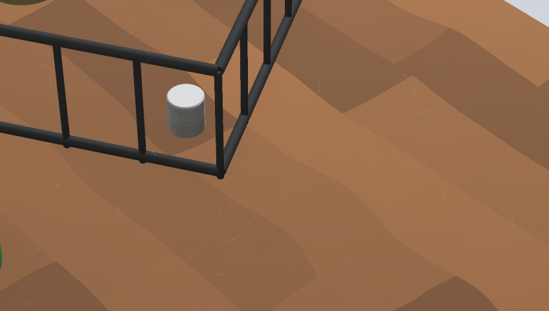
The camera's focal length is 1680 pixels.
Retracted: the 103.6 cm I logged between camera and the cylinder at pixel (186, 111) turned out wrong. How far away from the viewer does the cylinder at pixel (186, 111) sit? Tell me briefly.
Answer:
Somewhere near 103.8 cm.
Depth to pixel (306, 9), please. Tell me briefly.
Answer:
Looks like 115 cm.
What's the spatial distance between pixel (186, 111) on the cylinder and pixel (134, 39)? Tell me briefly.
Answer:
Roughly 10.8 cm in a straight line.
